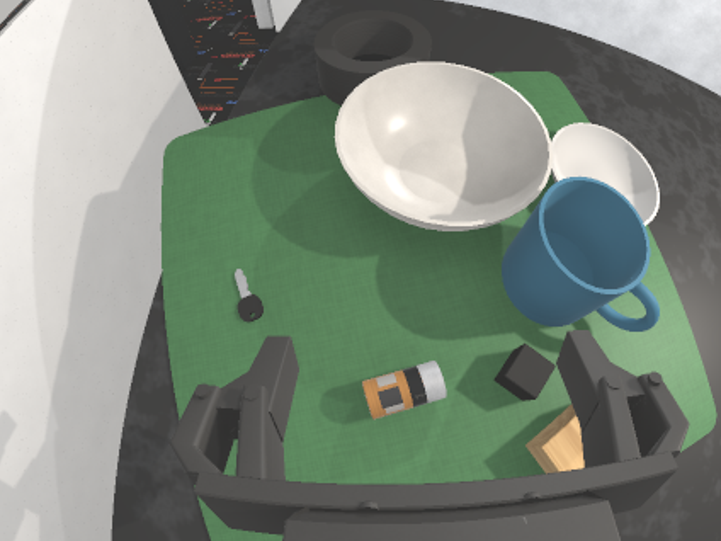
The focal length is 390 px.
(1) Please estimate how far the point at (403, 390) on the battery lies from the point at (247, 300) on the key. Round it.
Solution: 13 centimetres
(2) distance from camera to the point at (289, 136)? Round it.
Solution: 34 centimetres
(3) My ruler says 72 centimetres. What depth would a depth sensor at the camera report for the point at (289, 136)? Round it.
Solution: 72 centimetres
